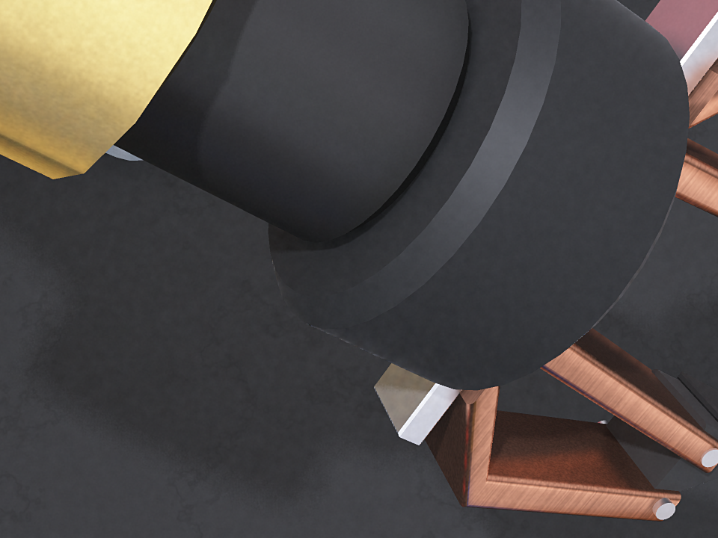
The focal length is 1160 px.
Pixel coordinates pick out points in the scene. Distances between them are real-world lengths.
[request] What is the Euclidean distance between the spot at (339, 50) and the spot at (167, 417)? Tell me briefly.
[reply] Estimated: 0.336 meters.
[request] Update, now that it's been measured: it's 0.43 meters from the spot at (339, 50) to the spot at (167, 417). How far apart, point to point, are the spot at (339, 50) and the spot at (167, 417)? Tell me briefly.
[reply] It comes to 0.43 meters.
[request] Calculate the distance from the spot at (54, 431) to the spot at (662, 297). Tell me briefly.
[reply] I get 0.338 meters.
